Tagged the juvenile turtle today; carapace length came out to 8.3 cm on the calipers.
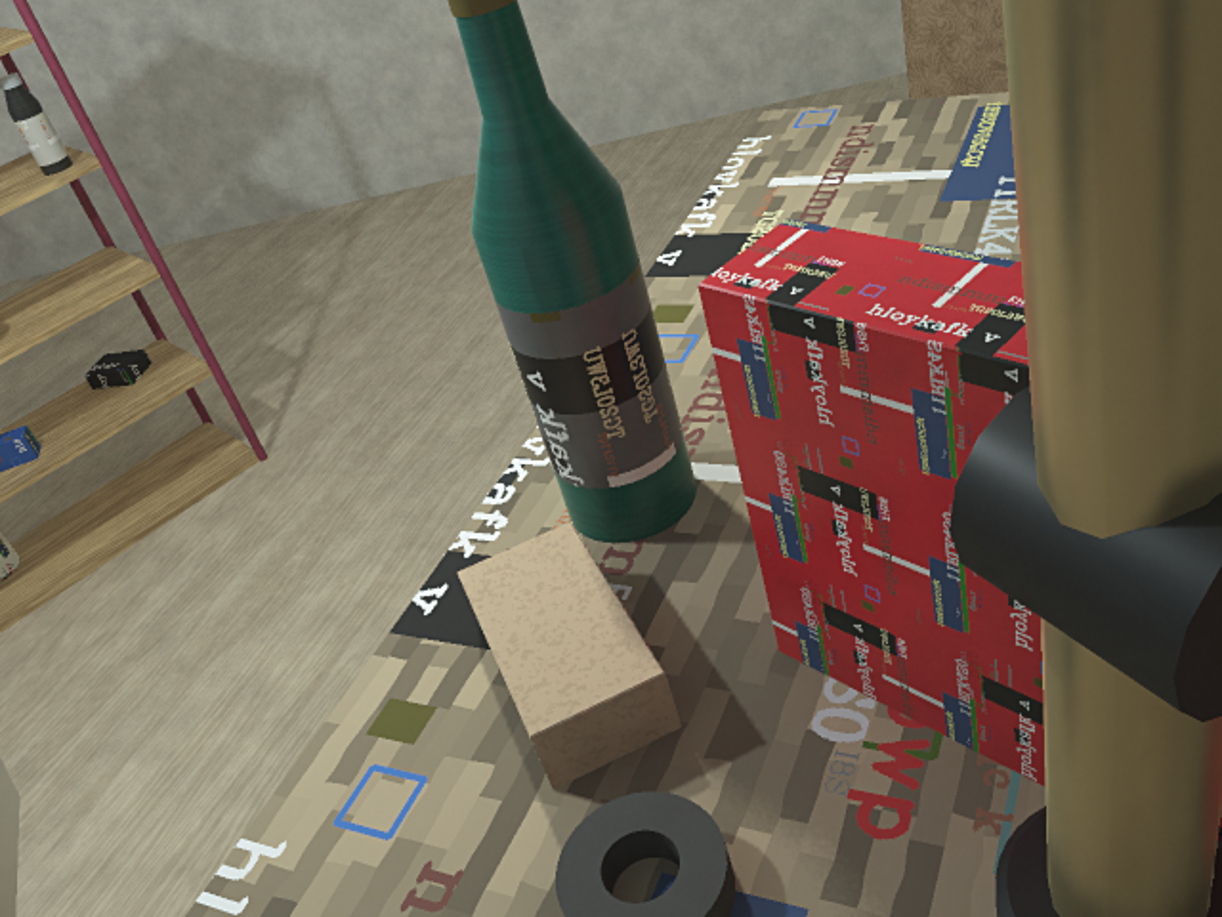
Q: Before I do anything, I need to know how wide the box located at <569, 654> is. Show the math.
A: Depth ≈ 51.9 cm
Edge pixels: (504, 681), (633, 623)
Size in pixels = sqrt((633 - 504)^2 + (681 - 623)^2) = 141 px
Focal length ≈ 1130 px
Real size = depth * size in pixels / focal length = 51.9 * 141 / 1130 = 6.5 cm
